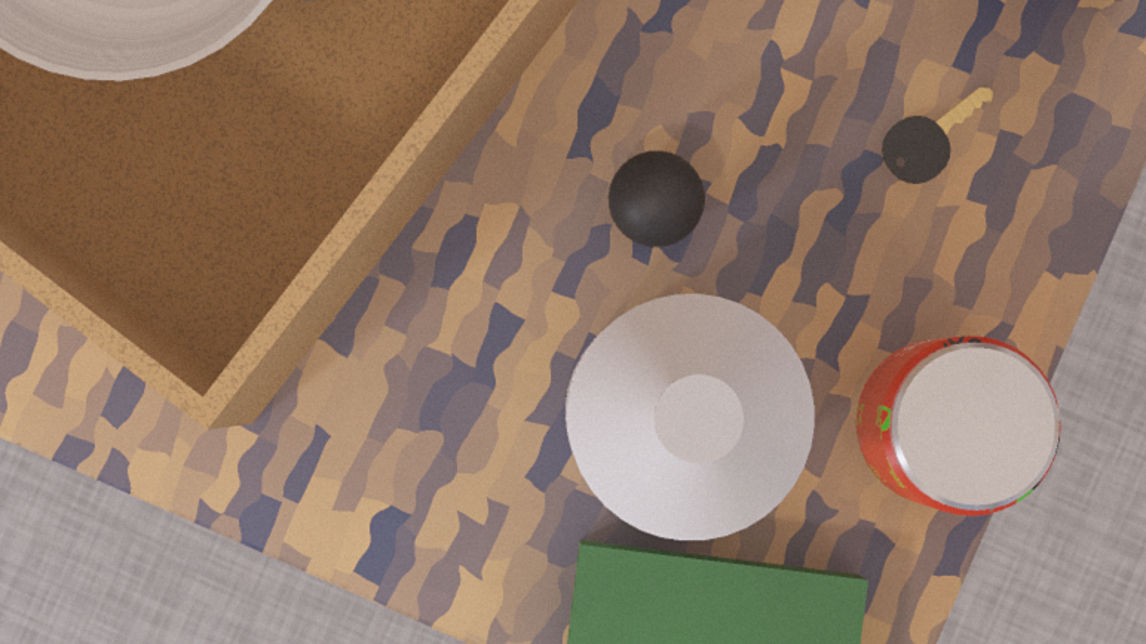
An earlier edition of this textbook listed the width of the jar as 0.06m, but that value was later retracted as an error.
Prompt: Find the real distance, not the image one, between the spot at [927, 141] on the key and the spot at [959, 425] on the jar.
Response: Around 0.19m

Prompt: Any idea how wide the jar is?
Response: Around 0.07m

